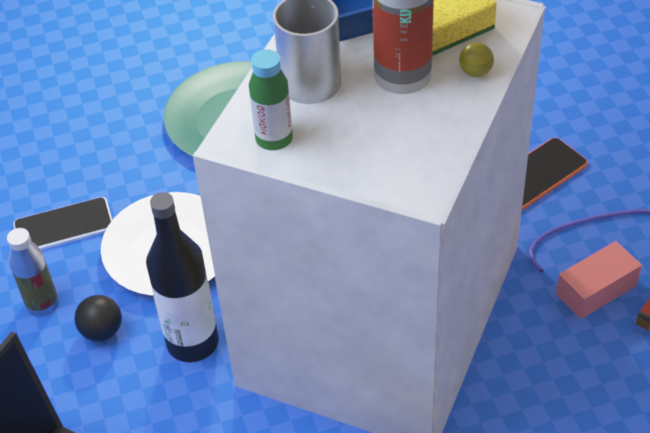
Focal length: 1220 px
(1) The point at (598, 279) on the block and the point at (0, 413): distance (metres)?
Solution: The direct distance between the point at (598, 279) on the block and the point at (0, 413) works out to 0.83 meters.
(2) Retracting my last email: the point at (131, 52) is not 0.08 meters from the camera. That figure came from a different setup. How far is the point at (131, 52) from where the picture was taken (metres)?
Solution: Along the camera's viewing axis, the point at (131, 52) is 2.17 meters out.
